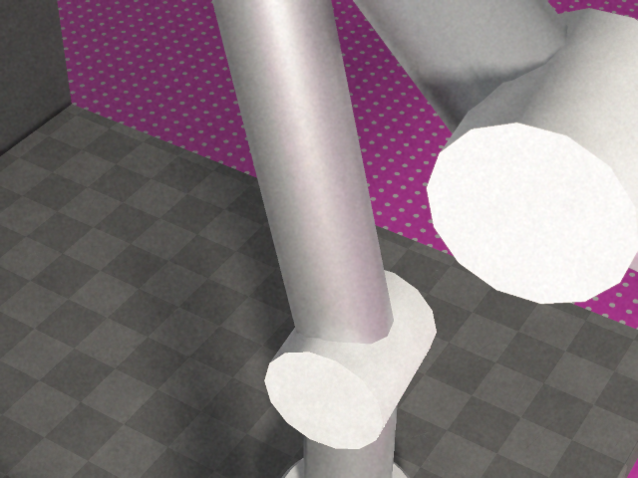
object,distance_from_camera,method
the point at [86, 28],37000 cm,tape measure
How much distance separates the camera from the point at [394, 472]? 101.2 cm, roughly.
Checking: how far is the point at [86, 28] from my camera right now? That 37000 cm doesn't fit this picture. I'd estimate 294.9 cm.
